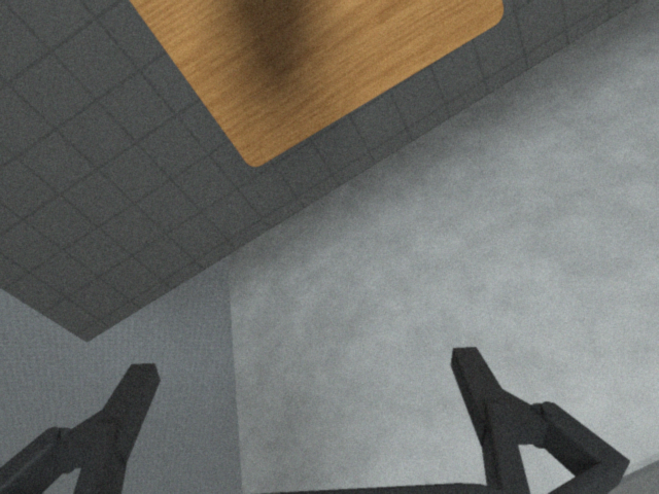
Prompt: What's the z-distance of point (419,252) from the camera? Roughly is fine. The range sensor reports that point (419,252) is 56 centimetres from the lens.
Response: That's 56 centimetres.

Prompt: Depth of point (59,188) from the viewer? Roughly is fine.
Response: Depth: 28 centimetres.

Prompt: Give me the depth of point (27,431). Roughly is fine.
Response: The depth is 123 centimetres.

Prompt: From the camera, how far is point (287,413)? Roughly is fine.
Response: Depth: 49 centimetres.

